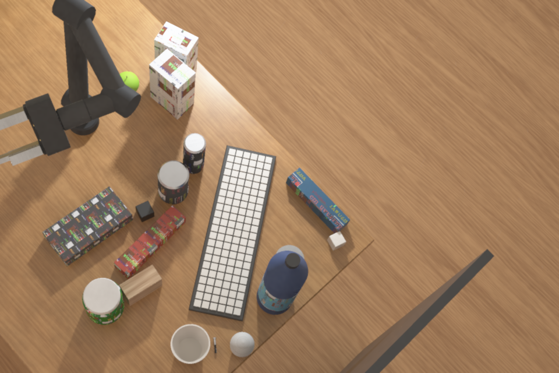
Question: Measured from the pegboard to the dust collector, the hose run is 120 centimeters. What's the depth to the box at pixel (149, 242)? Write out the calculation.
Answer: Actual size ≈ 19.9 cm
Edges: (120, 271), (180, 213)
Size in pixels = √((180 - 120)² + (271 - 213)²) = 83 px
Focal length ≈ 790 px
Distance = focal length · actual size / size in pixels = 790 · 19.9 / 83 = 189.4 cm
